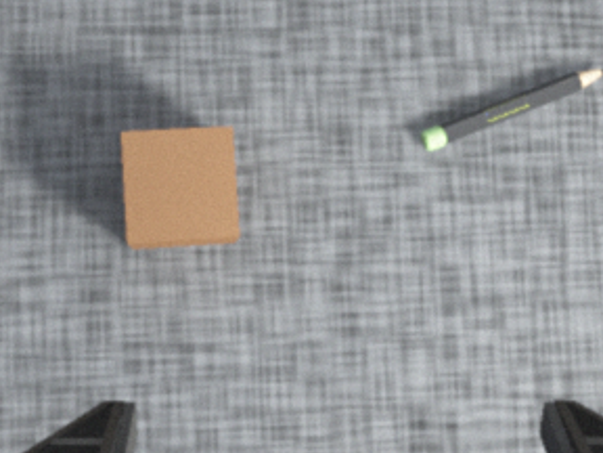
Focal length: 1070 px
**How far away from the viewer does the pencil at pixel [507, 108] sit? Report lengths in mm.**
457 millimetres

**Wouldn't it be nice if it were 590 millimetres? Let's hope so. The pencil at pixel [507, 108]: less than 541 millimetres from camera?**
yes

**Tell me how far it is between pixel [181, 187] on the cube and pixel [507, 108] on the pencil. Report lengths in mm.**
148 millimetres

